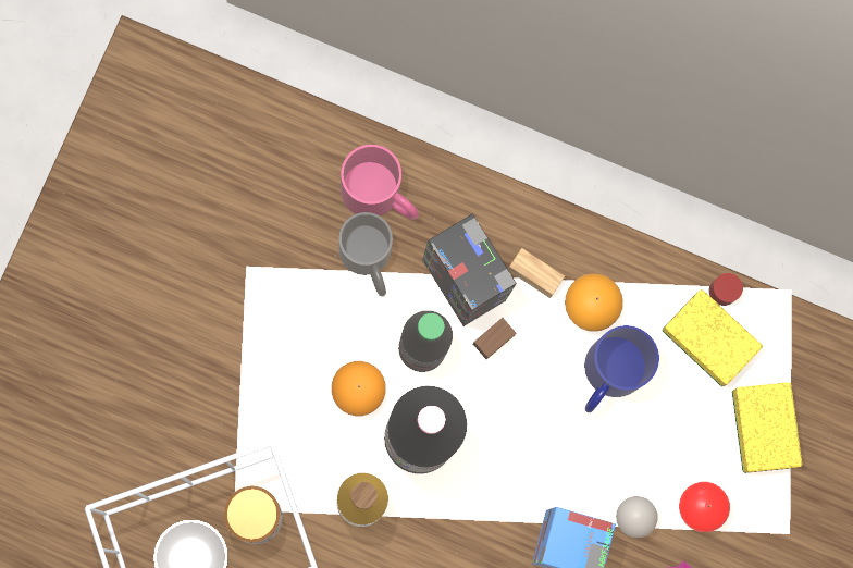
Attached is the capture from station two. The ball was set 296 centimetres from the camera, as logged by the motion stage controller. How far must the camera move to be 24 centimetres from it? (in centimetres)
272 centimetres.

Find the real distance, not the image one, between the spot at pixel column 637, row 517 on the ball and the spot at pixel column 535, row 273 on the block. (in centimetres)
Roughly 37 centimetres.

